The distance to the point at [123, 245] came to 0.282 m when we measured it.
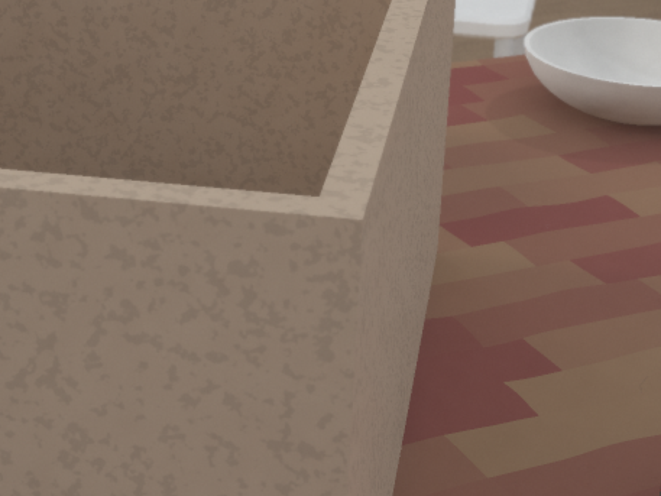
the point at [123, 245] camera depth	0.282 m
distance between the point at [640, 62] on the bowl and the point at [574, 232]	0.184 m
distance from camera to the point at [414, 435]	0.473 m
